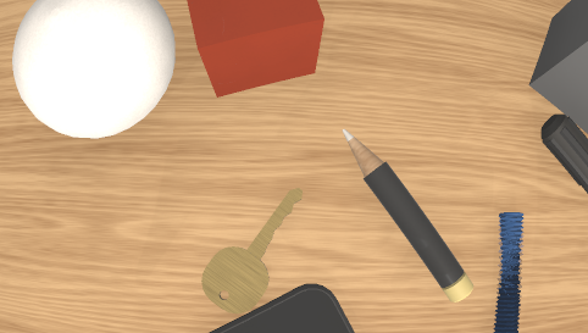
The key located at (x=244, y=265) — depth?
~159 mm

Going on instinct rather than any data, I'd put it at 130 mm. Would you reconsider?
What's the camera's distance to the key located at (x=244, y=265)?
~159 mm

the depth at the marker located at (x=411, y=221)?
~156 mm

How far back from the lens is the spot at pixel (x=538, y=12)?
~196 mm

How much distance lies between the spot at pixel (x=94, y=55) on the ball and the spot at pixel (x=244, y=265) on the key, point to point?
~97 mm

